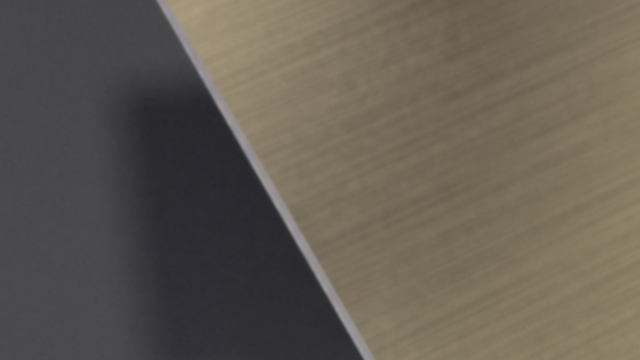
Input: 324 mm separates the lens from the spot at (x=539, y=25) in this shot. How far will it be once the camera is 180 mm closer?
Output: 144 mm.
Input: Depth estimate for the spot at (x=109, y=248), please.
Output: About 285 mm.
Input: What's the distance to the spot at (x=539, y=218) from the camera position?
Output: About 302 mm.
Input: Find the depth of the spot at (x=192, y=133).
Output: About 298 mm.
